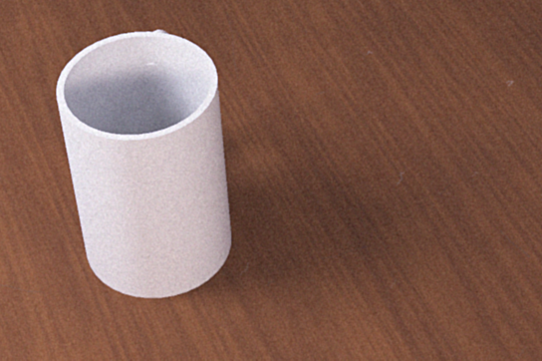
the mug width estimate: 0.073 metres
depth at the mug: 0.692 metres
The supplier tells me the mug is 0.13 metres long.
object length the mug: 0.13 metres
